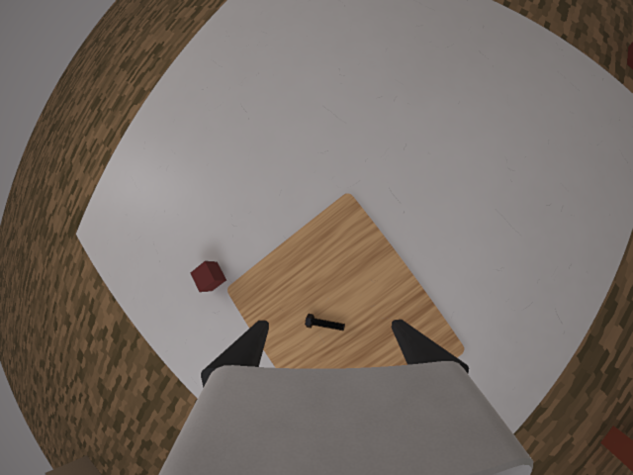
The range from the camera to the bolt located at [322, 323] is 412 millimetres.
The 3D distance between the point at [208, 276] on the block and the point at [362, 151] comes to 309 millimetres.
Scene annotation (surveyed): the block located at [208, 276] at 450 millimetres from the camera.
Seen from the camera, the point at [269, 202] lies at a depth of 476 millimetres.
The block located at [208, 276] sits 450 millimetres from the camera.
